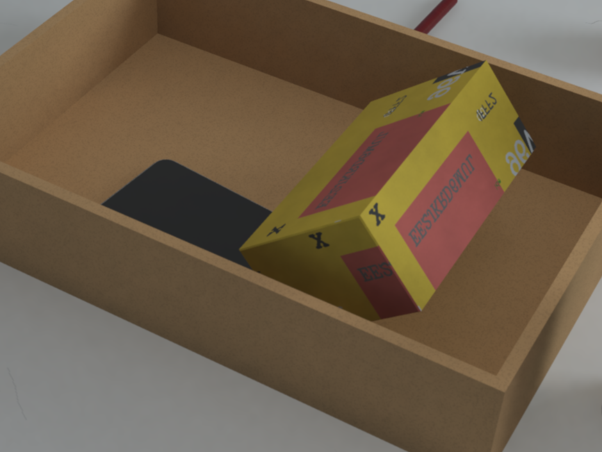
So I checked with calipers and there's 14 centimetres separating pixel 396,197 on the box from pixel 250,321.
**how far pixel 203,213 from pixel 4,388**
The vector from pixel 203,213 to pixel 4,388 has a length of 23.5 centimetres.

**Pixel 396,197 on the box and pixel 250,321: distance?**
From pixel 396,197 on the box to pixel 250,321 it is 14 centimetres.

